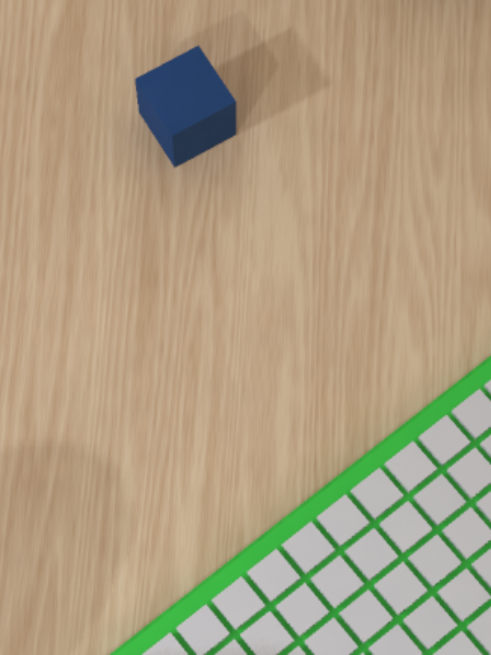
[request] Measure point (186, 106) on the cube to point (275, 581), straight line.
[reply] 0.219 m
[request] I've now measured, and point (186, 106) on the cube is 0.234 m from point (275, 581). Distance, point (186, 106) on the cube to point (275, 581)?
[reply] 0.234 m
